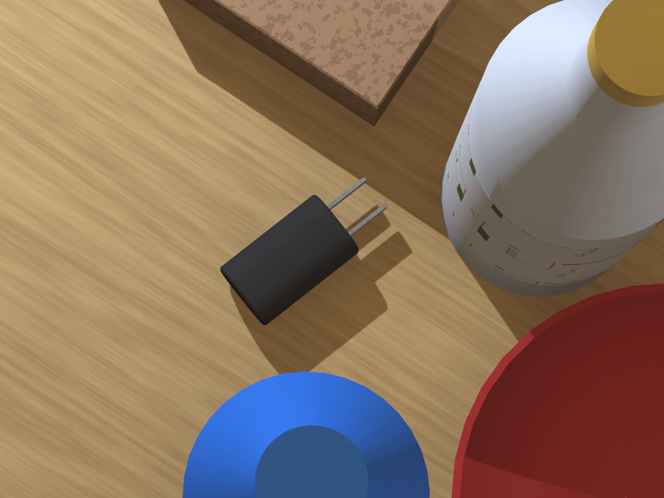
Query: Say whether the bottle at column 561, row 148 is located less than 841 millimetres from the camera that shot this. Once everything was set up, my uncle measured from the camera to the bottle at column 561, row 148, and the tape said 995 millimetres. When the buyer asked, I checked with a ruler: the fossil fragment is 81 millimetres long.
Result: No
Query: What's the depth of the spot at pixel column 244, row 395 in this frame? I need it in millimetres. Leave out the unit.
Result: 1019
